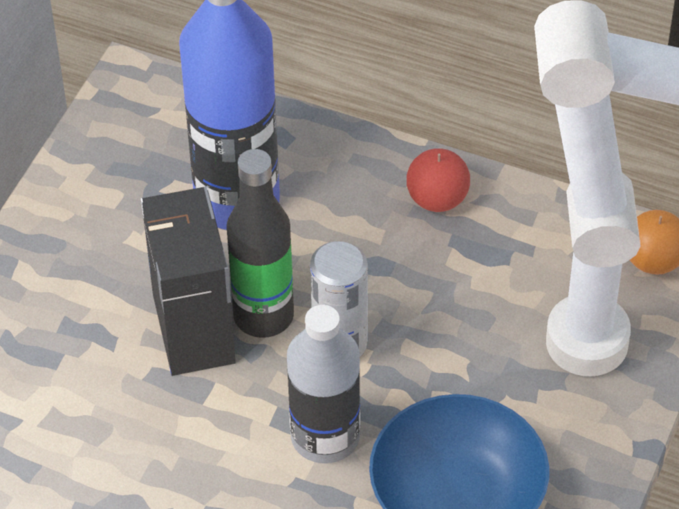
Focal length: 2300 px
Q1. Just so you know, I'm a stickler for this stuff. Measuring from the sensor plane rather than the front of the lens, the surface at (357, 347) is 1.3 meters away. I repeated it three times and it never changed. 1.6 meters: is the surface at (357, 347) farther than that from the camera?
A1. No.

